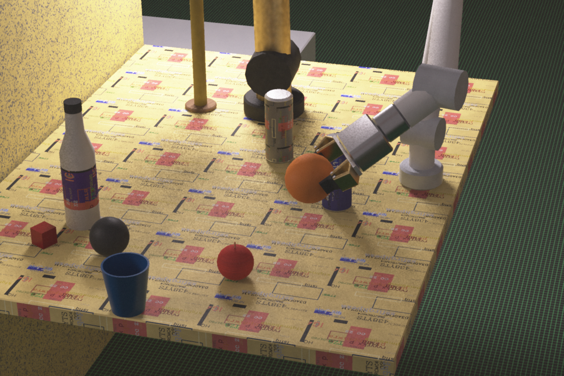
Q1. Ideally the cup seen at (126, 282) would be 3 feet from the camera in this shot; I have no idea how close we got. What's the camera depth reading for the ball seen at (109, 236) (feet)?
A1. The camera is separated from the ball seen at (109, 236) by 7 feet.

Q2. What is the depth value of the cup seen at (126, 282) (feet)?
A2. Seen from the camera, the cup seen at (126, 282) lies at a depth of 6.5 feet.

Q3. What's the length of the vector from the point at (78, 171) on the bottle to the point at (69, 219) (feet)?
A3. Straight-line distance, the point at (78, 171) on the bottle to the point at (69, 219): 0.3 feet.

